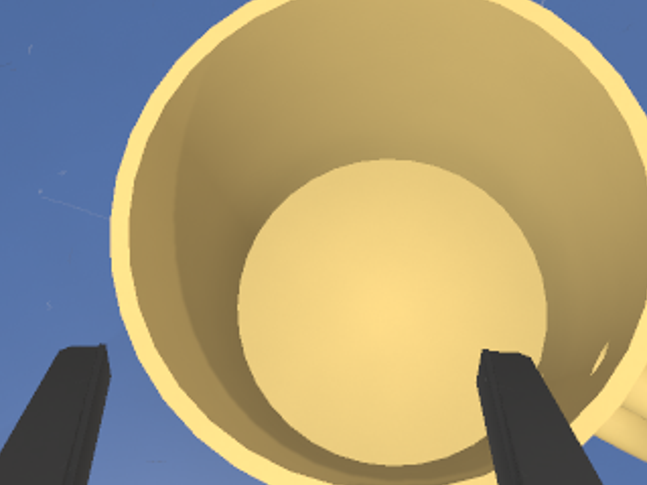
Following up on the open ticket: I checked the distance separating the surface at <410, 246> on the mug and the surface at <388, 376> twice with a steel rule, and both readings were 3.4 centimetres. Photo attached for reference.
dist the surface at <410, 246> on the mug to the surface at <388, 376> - 3.4 centimetres
